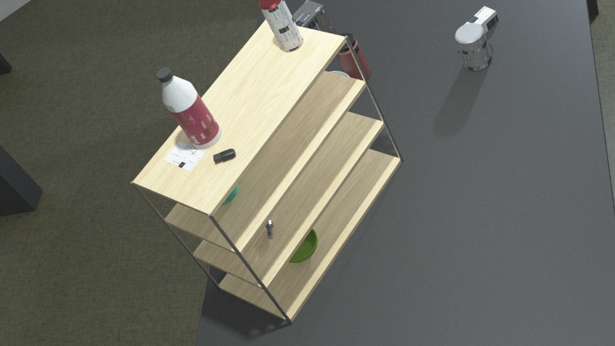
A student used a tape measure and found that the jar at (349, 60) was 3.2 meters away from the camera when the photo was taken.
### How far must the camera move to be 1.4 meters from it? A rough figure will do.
1.8 meters

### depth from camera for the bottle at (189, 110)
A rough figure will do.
2.4 meters

